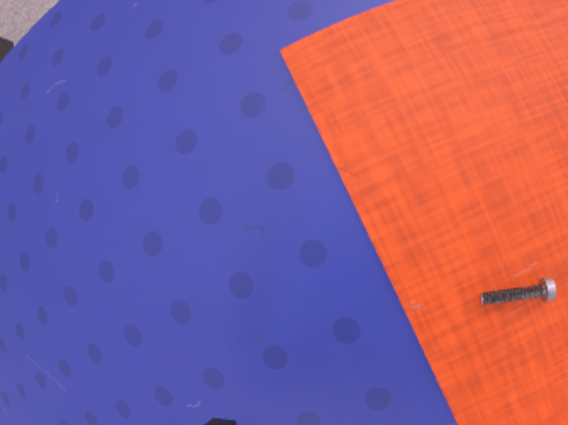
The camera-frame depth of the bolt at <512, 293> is 8.7 cm.
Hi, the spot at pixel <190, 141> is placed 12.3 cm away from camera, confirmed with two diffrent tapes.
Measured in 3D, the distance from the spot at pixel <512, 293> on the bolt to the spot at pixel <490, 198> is 2.9 cm.
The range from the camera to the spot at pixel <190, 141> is 12.3 cm.
